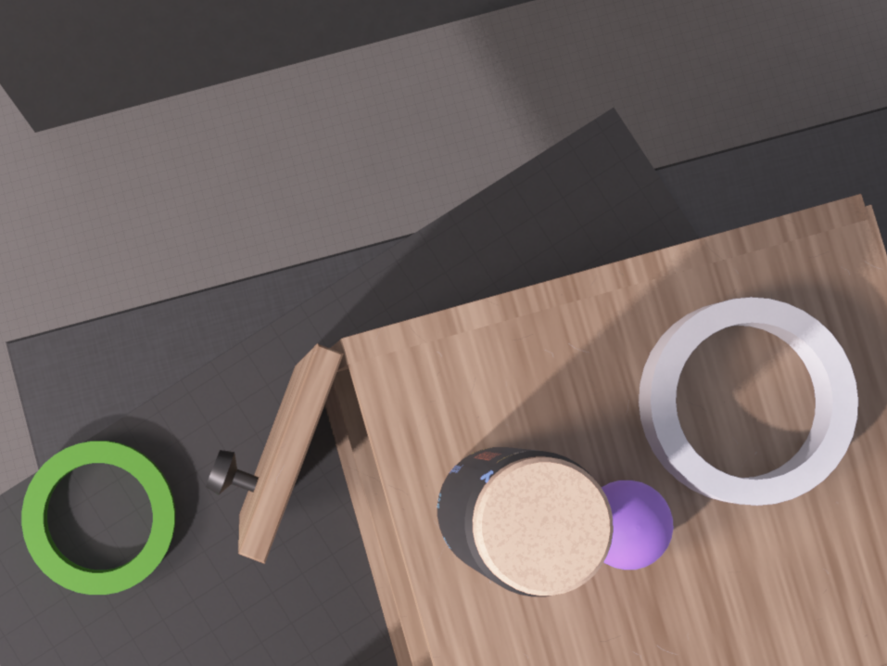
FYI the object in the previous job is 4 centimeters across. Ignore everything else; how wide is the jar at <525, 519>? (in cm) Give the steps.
Distance ≈ 70.2 cm
Edge pixels: (489, 578), (563, 456)
Apparent size = √((563 - 489)² + (578 - 456)²) = 143 px
Focal length ≈ 1670 px
Actual size = distance · apparent size / focal length = 70.2 · 143 / 1670 = 6.0 cm
